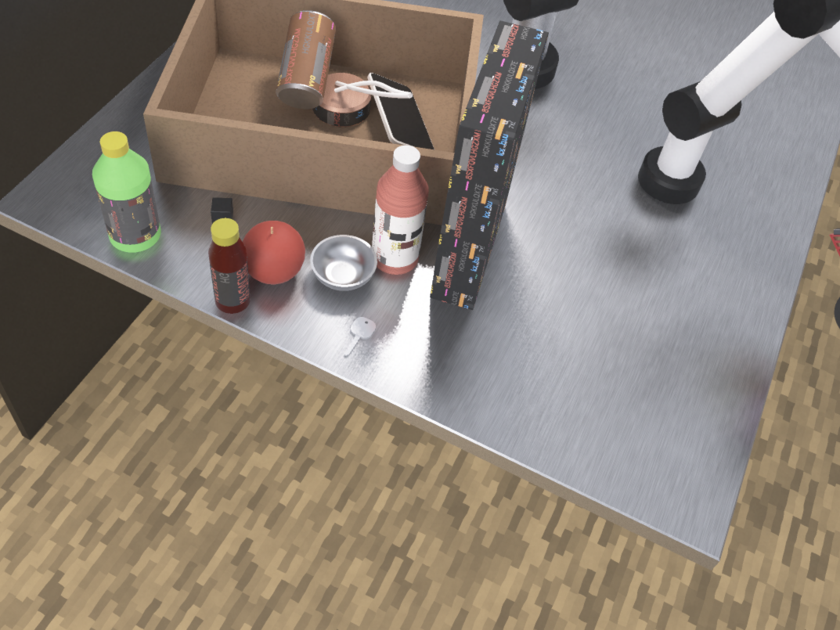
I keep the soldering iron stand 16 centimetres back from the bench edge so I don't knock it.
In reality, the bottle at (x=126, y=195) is 6.3 centimetres wide.
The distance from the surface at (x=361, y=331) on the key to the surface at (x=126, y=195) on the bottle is 31.7 centimetres.
